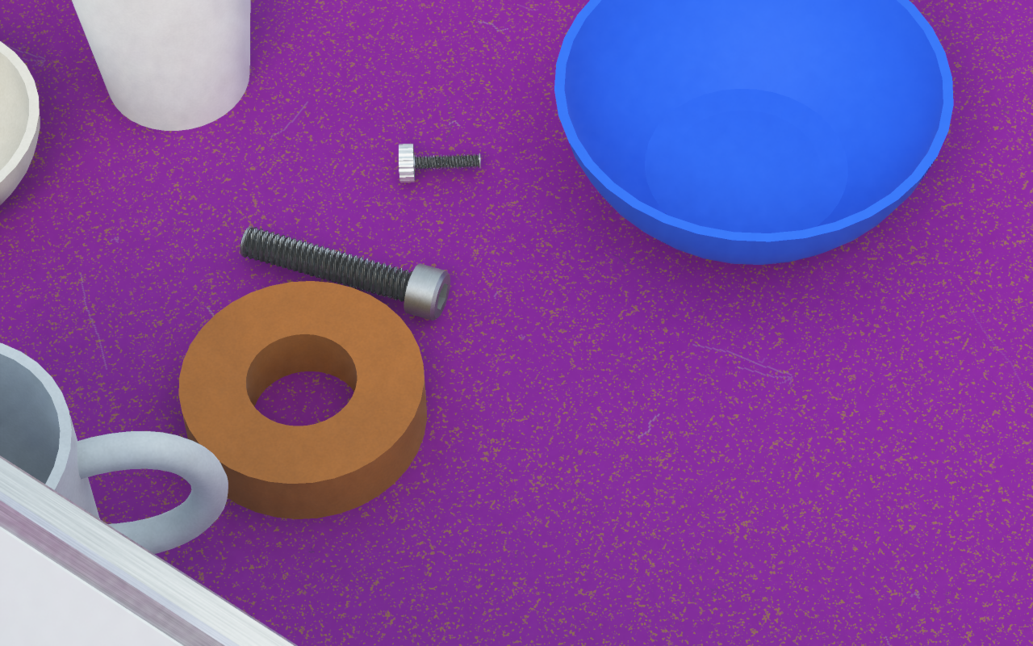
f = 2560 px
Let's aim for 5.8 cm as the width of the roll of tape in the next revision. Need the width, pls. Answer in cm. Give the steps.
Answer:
Distance from the camera ≈ 73.2 cm
Edges: (185, 423), (424, 376)
Apparent span = √((424 - 185)² + (423 - 376)²) = 244 px
Real span = distance from the camera · apparent span / focal length = 73.2 · 244 / 2560 = 7.0 cm
